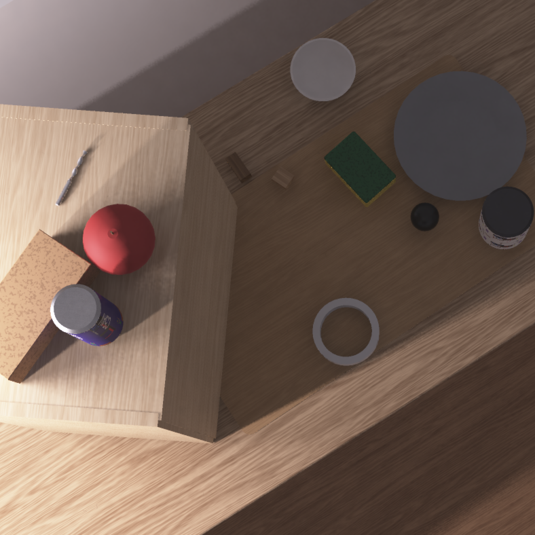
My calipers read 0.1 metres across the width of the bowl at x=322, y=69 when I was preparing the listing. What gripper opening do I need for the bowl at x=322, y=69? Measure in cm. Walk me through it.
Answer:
Actual size ≈ 10.0 cm (as stated)
So the width is 10.0 cm.
